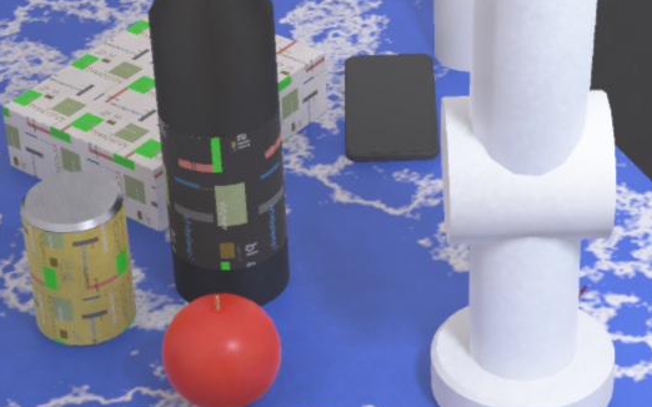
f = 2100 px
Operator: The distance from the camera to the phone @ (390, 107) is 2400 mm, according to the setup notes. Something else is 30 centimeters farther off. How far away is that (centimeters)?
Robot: 270 centimeters
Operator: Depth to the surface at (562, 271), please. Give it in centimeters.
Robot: 188 centimeters
